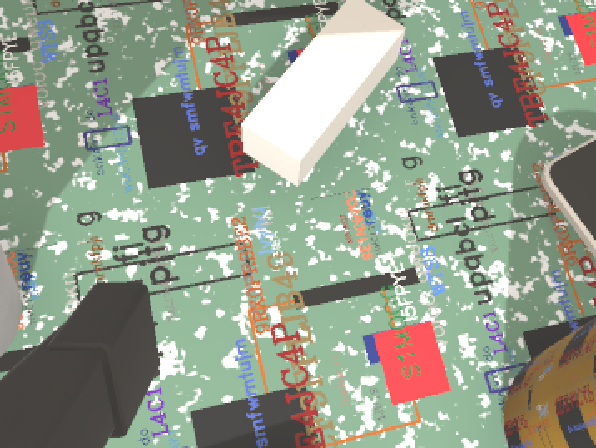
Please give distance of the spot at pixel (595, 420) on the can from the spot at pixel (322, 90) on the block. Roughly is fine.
20 centimetres
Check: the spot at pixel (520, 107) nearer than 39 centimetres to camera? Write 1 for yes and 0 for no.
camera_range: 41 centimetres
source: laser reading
0
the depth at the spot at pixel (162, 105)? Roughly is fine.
40 centimetres
